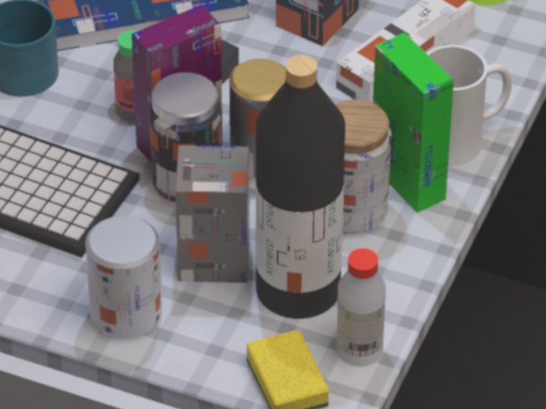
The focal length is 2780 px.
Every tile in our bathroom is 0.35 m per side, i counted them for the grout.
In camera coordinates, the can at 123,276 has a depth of 2.76 m.
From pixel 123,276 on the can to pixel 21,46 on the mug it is 0.39 m.
